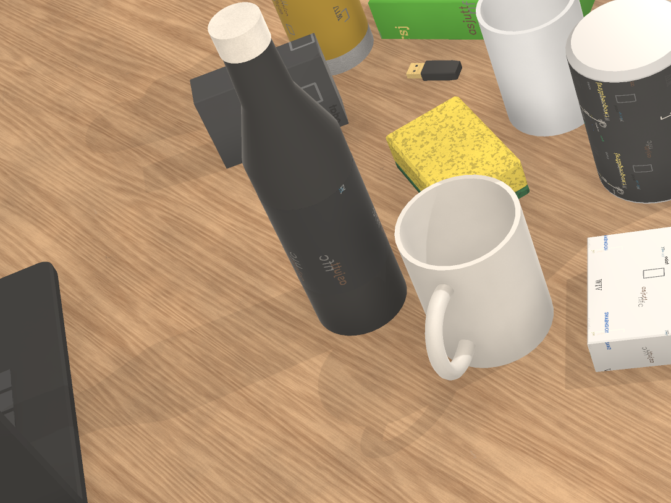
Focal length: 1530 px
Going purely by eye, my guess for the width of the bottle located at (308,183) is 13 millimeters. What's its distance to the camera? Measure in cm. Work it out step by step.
Actual size: about 5.9 cm
Edges: (255, 190), (347, 145)
Size in the image = sqrt((347 - 255)^2 + (190 - 145)^2) = 102 px
Distance = focal length * actual size / size in the image = 1530 * 5.9 / 102 = 88.5 cm
